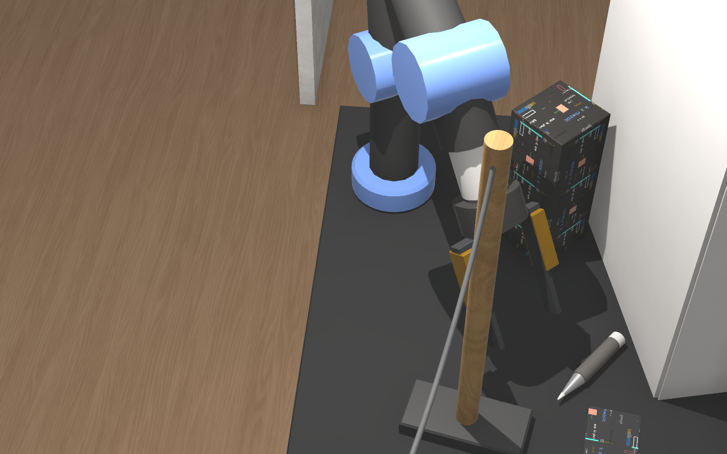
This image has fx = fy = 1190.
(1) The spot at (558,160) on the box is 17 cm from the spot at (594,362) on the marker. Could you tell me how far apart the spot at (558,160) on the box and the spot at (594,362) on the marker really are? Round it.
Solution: 17 cm
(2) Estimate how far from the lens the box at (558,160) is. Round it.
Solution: roughly 98 cm
